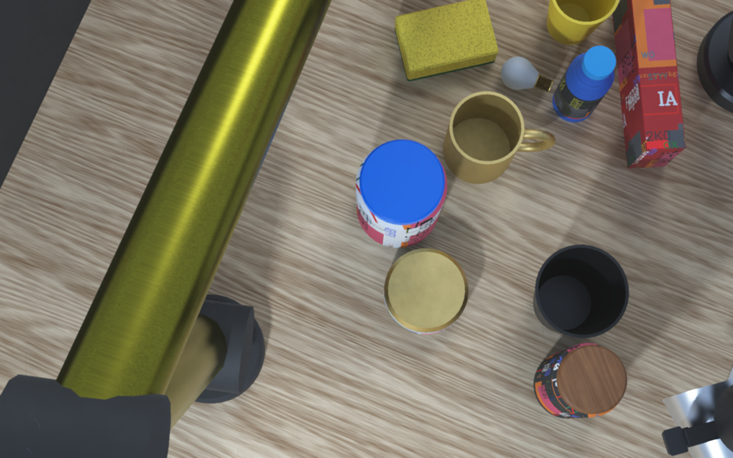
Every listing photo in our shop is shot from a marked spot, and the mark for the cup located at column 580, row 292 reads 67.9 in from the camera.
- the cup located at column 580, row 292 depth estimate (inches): 67.9
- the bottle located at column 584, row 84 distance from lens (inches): 63.6
